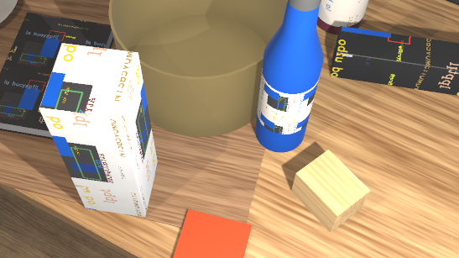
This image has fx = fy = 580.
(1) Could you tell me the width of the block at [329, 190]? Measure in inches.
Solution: 2.9 inches
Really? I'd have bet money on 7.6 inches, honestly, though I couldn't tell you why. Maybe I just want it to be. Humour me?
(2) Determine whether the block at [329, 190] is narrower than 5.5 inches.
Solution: yes
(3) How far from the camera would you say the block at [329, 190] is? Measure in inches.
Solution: 24.4 inches
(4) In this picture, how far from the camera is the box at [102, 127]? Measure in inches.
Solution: 19.4 inches
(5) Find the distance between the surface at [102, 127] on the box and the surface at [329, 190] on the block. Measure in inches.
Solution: 10.1 inches
